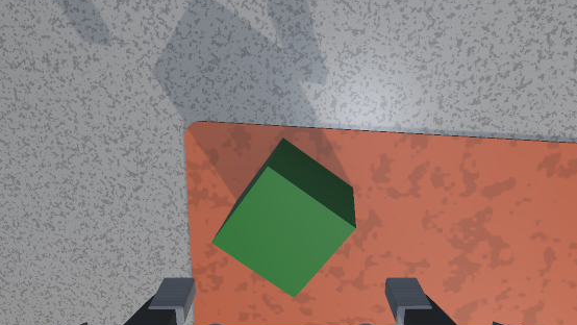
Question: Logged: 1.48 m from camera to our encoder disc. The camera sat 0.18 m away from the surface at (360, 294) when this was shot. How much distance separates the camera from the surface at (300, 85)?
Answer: 0.16 m from the camera.

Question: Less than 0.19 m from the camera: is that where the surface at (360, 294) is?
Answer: yes

